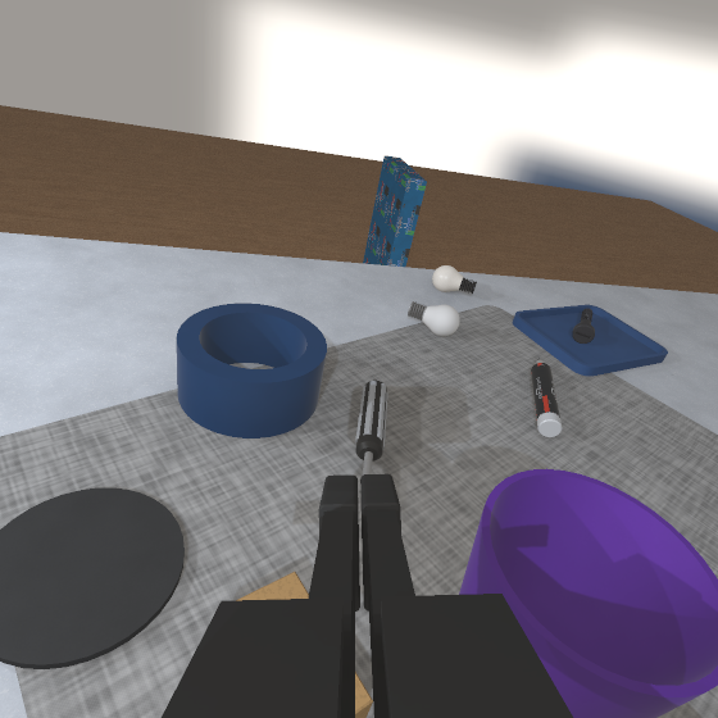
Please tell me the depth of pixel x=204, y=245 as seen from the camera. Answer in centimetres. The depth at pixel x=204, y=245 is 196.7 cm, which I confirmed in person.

196.7 cm

